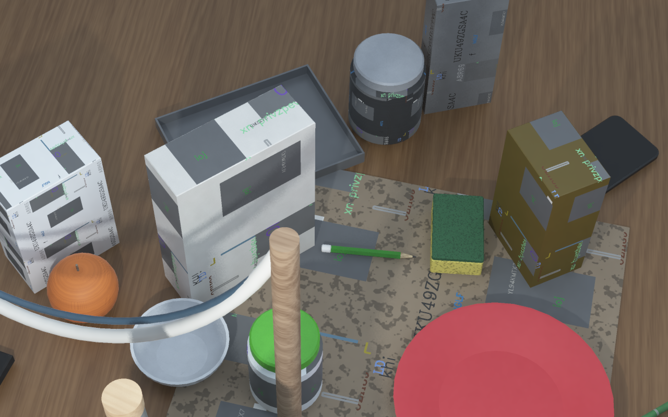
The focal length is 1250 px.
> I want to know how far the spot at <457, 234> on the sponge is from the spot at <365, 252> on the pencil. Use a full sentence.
Measured point to point, the spot at <457, 234> on the sponge and the spot at <365, 252> on the pencil are 0.1 m apart.
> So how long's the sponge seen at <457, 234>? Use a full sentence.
The span of the sponge seen at <457, 234> along its longest direction is 0.09 m.
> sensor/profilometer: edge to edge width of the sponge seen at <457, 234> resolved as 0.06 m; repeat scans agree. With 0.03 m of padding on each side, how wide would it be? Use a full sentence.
Going by the figure you gave, it's 0.12 m.
